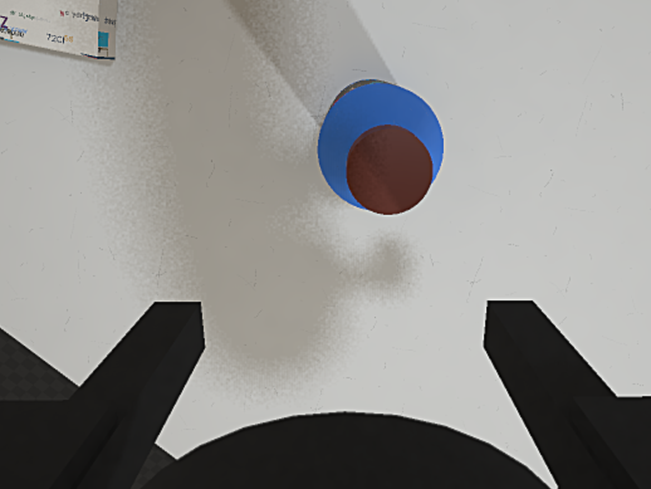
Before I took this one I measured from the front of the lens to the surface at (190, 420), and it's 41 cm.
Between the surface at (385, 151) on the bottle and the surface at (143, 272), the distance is 26 cm.
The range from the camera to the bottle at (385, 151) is 17 cm.
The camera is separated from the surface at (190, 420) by 41 cm.
